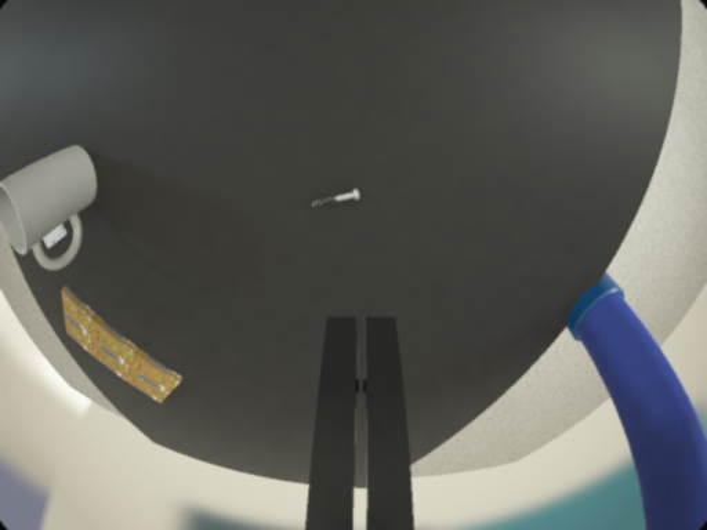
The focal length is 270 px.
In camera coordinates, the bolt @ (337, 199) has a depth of 177 mm.
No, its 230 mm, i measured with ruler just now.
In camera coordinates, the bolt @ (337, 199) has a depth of 230 mm.
